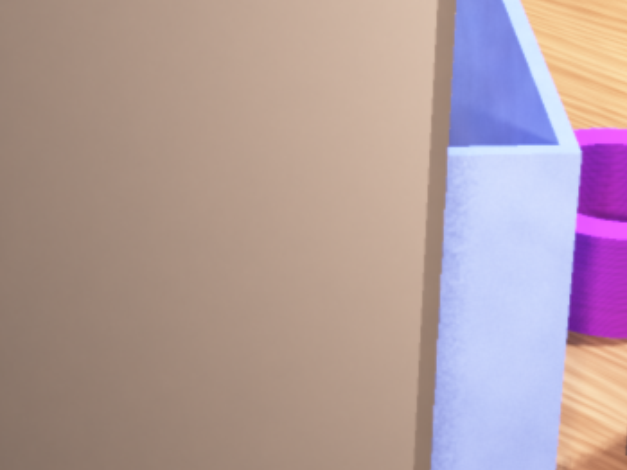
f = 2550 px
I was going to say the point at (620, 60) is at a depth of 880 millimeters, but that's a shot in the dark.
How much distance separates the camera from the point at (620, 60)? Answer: That's 1349 millimeters.
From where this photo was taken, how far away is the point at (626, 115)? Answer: Close to 1289 millimeters.
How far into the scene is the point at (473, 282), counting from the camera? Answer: It's about 773 millimeters away.
